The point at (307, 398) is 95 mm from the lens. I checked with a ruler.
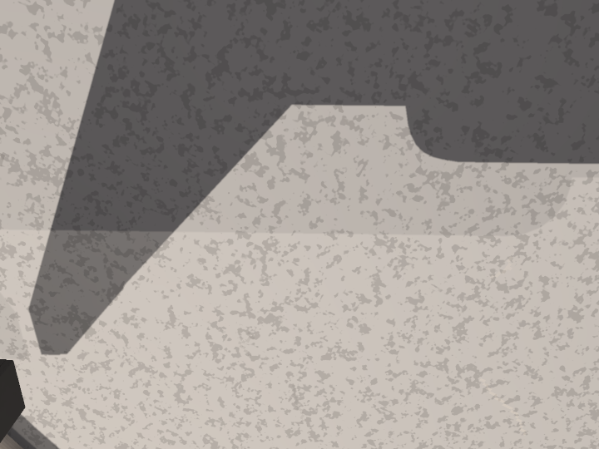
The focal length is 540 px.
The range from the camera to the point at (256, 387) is 95 mm.
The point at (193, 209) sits 82 mm from the camera.
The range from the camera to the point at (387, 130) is 76 mm.
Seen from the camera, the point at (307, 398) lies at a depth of 95 mm.
